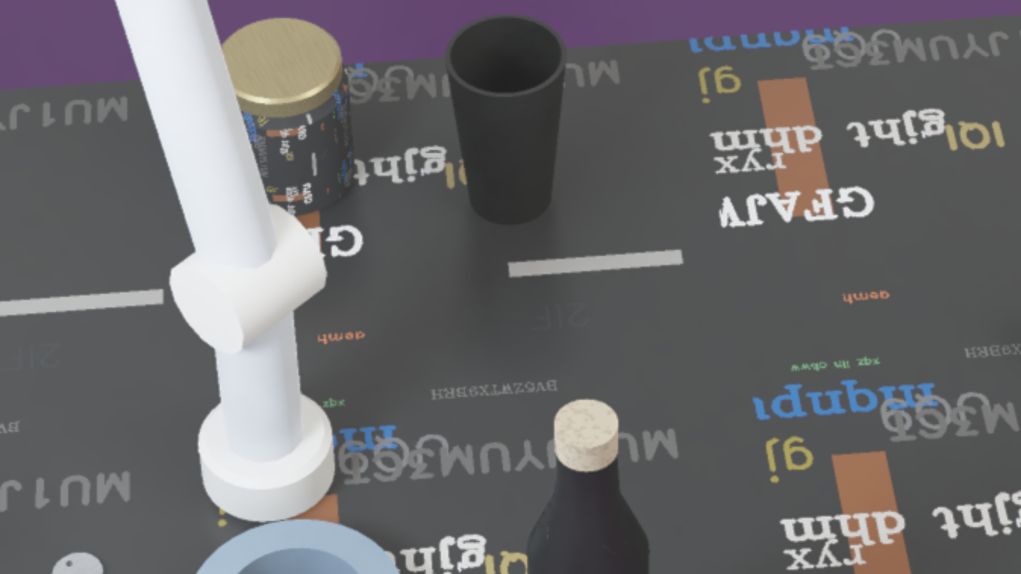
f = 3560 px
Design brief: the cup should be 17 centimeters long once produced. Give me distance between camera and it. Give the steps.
Actual span ≈ 12.5 cm
Edge pixels: (505, 14), (505, 224)
Span in pixels = 224 - 14 = 210 px
Distance from the camera = focal length * actual span / span in pixels = 3560 * 12.5 / 210 = 211.9 cm
